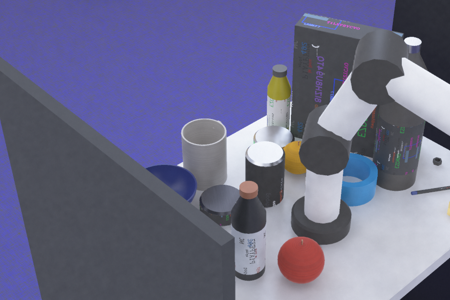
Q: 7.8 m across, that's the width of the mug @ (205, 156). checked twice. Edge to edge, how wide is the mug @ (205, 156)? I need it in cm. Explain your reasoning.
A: 7.8 m can't be right, so I'll go by the picture.
Depth ≈ 151.0 cm
Edges: (182, 155), (226, 154)
Size in the image = √((226 − 182)² + (155 − 154)²) = 44 px
Focal length ≈ 790 px
Actual size = depth × size in the image / focal length = 151.0 × 44 / 790 = 8.4 cm
